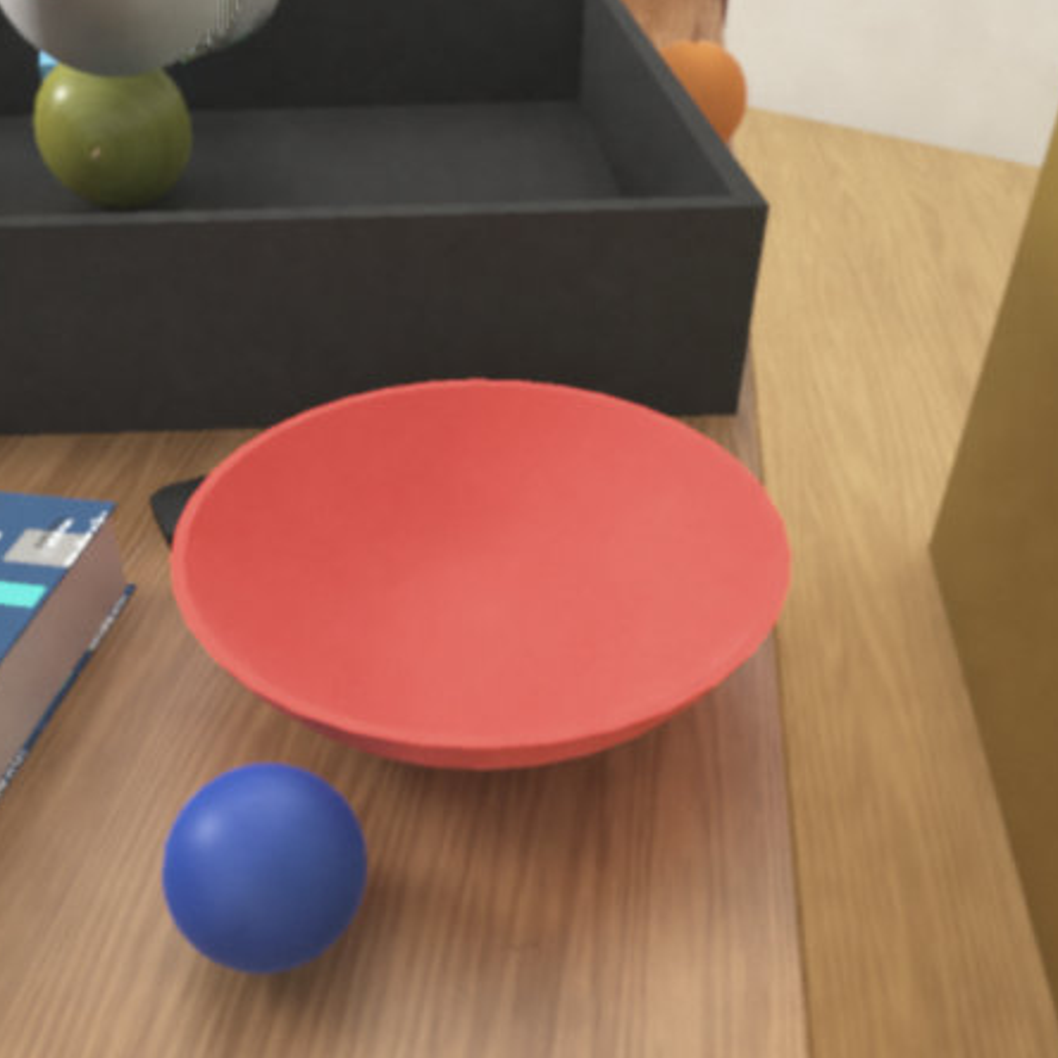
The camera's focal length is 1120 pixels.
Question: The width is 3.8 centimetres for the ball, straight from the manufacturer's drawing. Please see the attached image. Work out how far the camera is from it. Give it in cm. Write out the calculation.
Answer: Physical span ≈ 3.8 cm (given)
Edges: (163, 868), (365, 868)
Span in pixels = 365 − 163 = 202 px
Depth = focal length × physical span / span in pixels = 1120 × 3.8 / 202 = 21.1 cm
